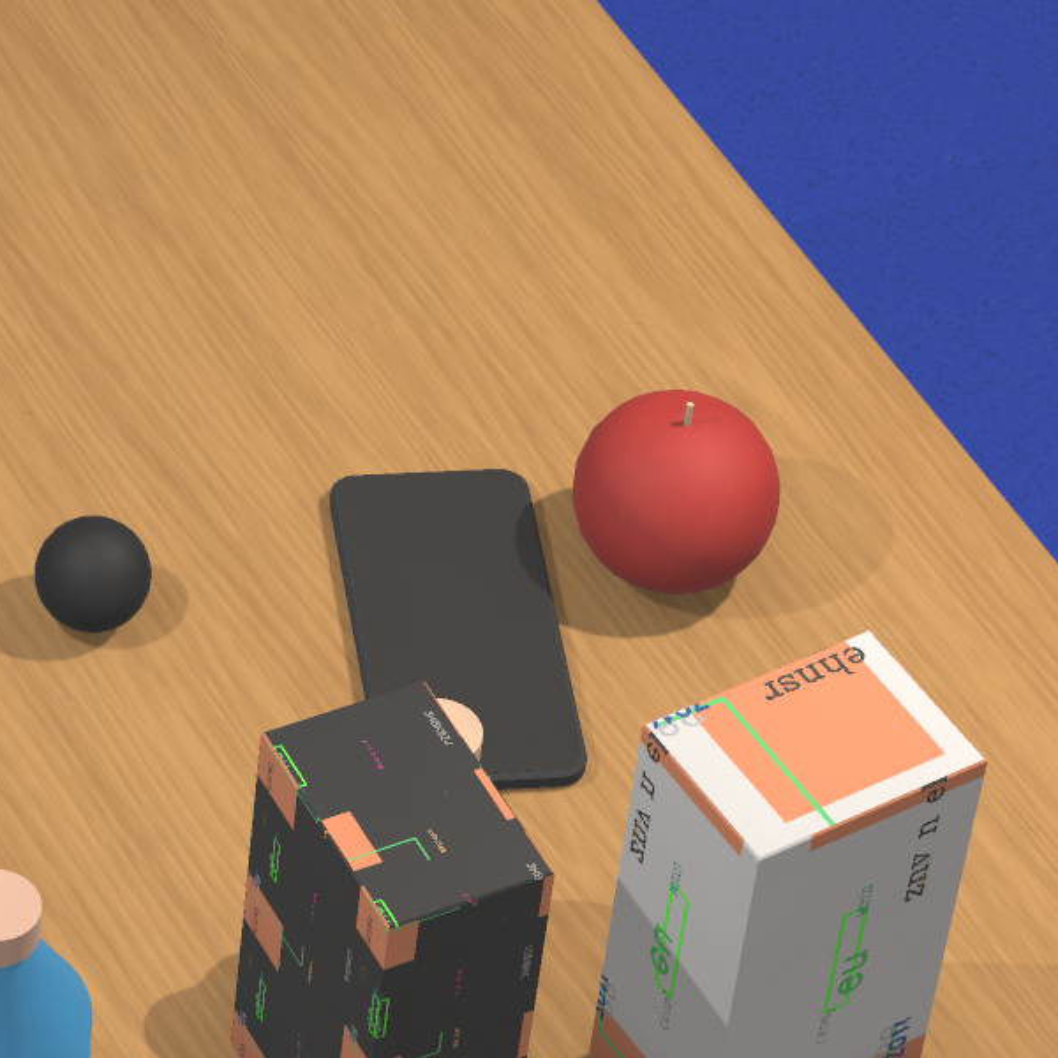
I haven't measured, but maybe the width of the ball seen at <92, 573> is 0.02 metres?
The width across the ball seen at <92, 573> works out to 0.04 metres.
